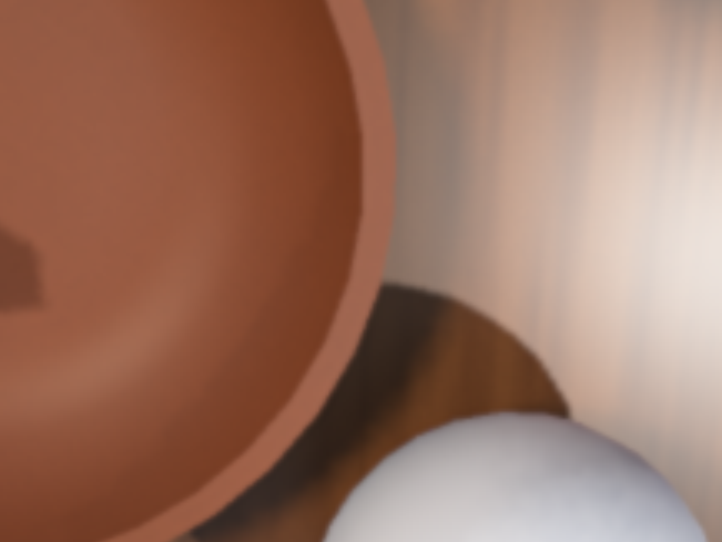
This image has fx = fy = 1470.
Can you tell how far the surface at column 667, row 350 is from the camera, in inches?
6.6

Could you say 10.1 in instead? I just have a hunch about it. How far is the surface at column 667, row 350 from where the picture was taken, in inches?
6.6

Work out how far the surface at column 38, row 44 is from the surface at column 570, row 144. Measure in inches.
2.2

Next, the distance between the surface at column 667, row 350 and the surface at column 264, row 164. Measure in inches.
2.1

